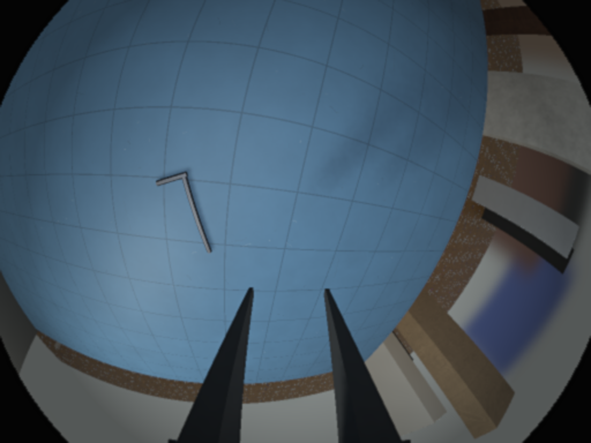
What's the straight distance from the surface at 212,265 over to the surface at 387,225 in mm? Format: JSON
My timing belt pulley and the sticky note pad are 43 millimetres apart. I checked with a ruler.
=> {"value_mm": 197}
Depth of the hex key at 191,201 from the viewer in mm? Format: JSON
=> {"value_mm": 144}
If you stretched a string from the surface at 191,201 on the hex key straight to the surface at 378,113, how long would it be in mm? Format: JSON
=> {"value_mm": 184}
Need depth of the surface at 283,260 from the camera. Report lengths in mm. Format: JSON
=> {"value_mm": 197}
